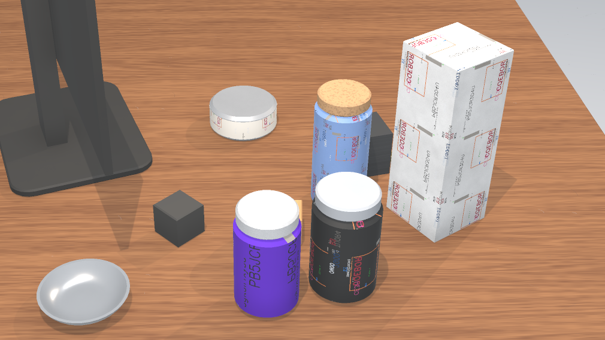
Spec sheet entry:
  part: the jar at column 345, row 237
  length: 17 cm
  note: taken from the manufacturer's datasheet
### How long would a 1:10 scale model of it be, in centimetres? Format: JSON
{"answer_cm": 1.7}

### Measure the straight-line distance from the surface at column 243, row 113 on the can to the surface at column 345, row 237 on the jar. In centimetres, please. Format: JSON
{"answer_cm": 42.6}

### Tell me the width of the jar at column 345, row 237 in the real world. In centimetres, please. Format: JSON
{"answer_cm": 8.6}

